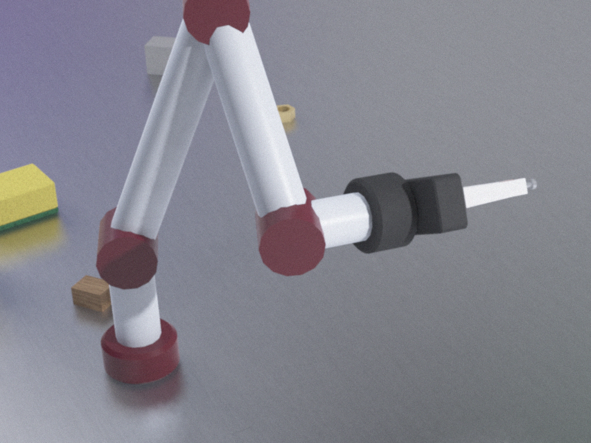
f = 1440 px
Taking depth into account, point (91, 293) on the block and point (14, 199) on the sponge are 0.22 meters apart.
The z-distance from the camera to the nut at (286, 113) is 1.87 meters.
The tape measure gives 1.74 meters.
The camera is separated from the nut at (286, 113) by 1.74 meters.
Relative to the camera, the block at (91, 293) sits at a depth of 1.39 meters.
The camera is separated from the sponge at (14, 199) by 1.54 meters.
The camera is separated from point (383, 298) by 1.4 meters.
